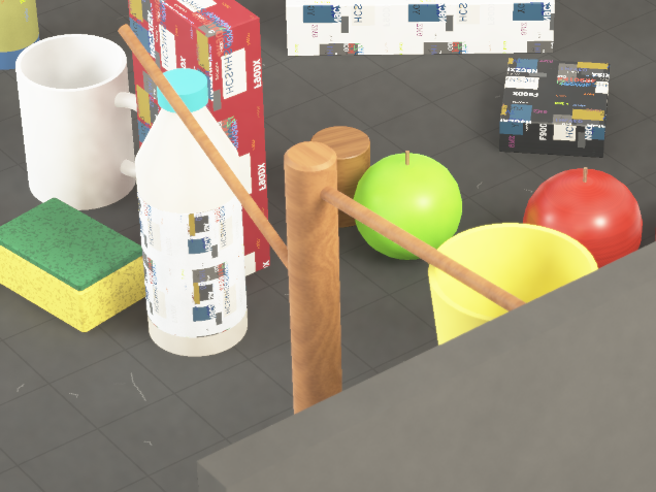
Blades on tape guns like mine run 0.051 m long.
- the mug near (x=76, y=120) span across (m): 0.07
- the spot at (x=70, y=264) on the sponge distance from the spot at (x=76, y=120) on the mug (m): 0.12
